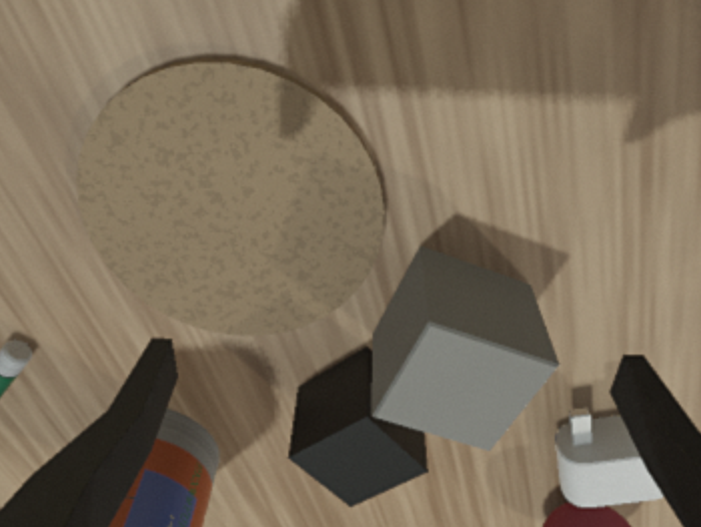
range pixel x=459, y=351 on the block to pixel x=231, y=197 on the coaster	8 cm
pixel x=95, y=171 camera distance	18 cm
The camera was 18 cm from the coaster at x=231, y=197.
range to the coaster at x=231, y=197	18 cm
